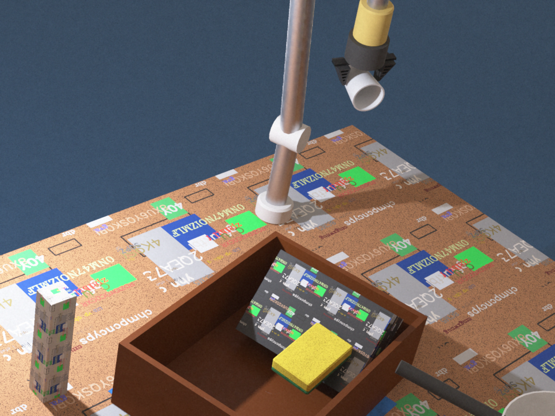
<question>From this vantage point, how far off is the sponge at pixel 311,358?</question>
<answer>Approximately 180 centimetres.</answer>
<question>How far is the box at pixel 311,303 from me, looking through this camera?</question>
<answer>Approximately 188 centimetres.</answer>
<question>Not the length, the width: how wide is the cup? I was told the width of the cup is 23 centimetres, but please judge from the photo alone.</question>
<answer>Approximately 8 centimetres.</answer>
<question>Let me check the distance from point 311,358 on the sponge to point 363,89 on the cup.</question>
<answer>Approximately 79 centimetres.</answer>
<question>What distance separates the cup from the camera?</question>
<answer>Approximately 242 centimetres.</answer>
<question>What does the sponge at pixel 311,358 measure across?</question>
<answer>Approximately 8 centimetres.</answer>
